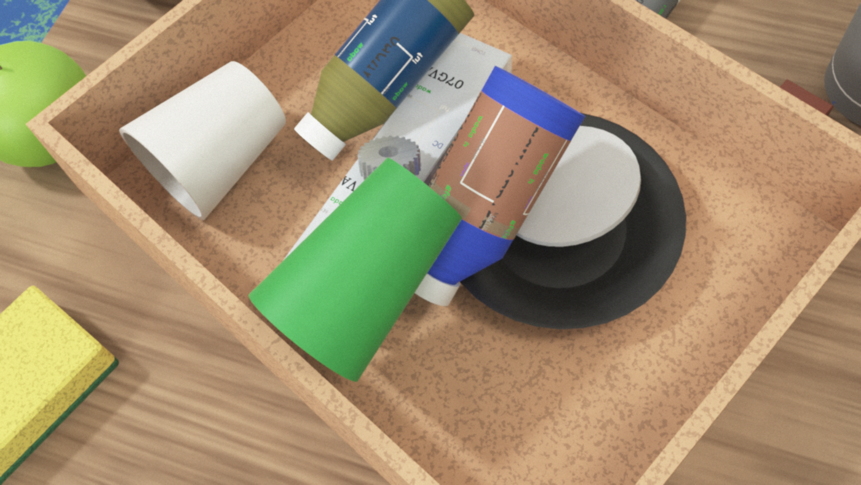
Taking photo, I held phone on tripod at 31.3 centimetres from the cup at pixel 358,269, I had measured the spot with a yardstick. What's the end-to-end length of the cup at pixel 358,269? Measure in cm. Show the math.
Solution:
Distance from the camera ≈ 31.3 cm (from the question)
Edge pixels: (297, 345), (425, 184)
Size in pixels = √((425 - 297)² + (345 - 184)²) = 206 px
Focal length ≈ 900 px
True size = distance from the camera × size in pixels / focal length = 31.3 × 206 / 900 = 7.2 cm
